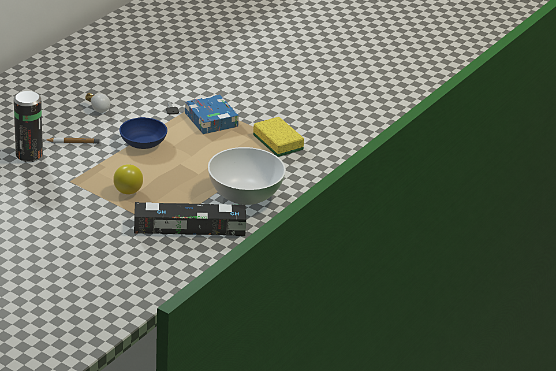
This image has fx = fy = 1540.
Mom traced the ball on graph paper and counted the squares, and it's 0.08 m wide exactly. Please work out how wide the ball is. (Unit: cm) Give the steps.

Physical size = 8.0 cm (as stated)
No estimate is needed, so the answer is 8.0 cm.
